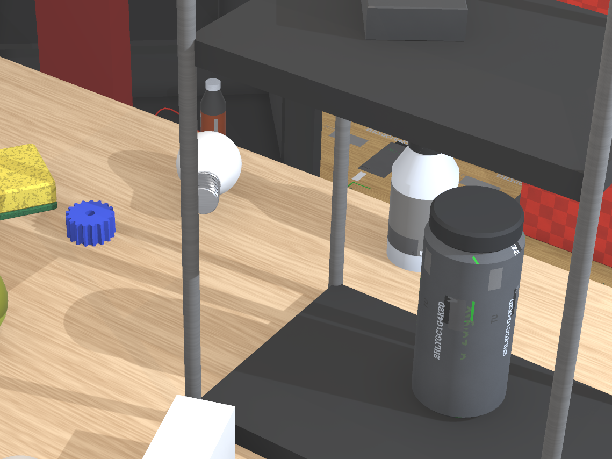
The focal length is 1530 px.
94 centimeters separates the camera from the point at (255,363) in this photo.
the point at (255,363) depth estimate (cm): 94
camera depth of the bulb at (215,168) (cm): 109
